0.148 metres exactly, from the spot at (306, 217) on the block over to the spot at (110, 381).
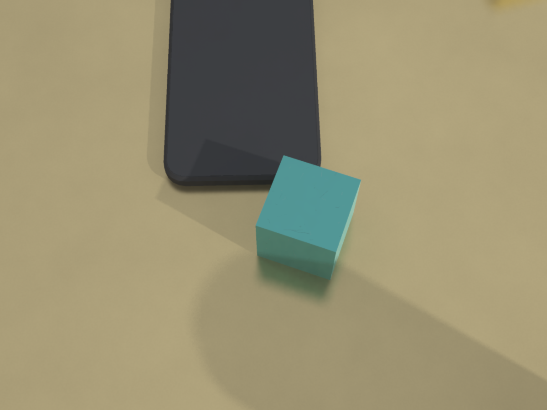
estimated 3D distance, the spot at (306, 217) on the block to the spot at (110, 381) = 0.148 metres
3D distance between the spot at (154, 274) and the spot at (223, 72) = 0.147 metres
